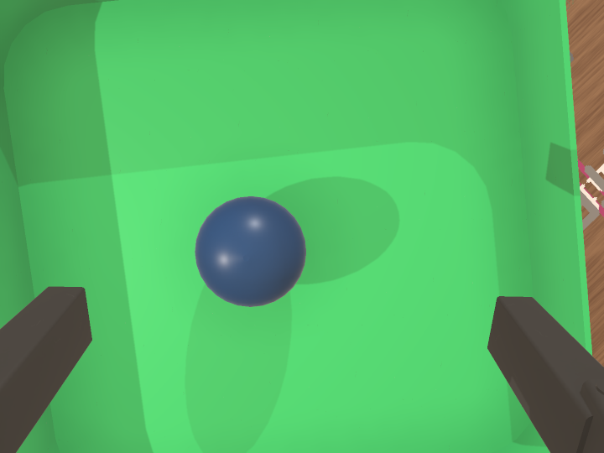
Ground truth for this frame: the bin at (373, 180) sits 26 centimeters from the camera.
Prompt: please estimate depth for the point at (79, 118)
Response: approx. 25.5 centimeters

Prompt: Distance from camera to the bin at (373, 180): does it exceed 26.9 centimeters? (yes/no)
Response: no

